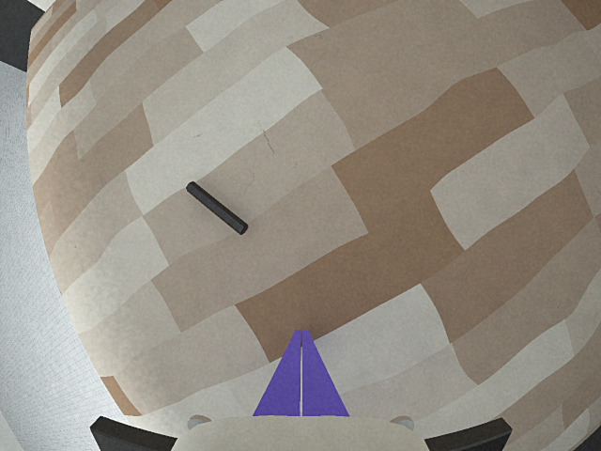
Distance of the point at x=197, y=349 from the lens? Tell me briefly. Looks like 5.2 in.
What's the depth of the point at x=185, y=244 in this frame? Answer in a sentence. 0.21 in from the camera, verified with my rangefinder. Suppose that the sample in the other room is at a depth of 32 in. That 0.21 in doesn't fit this picture. I'd estimate 5.2 in.
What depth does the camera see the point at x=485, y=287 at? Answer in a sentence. It's 4.3 in away.
